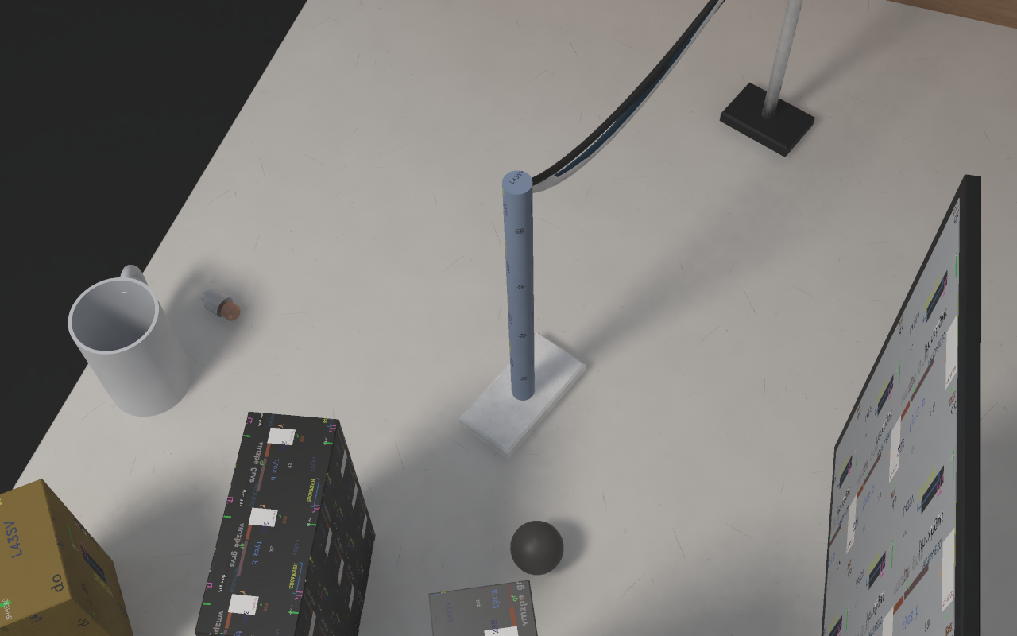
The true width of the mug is 3 inches.
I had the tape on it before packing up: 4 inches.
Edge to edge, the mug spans 4 inches.
